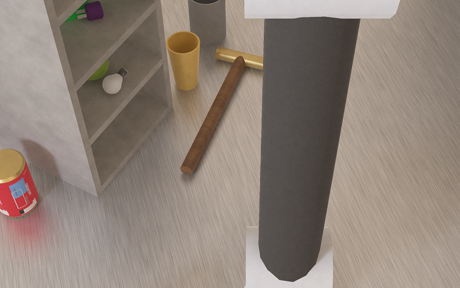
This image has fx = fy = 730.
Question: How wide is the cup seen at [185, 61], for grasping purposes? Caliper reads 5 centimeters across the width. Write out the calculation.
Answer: Actual span = 5.0 cm (as stated)
No estimate is needed, so the answer is 5.0 cm.
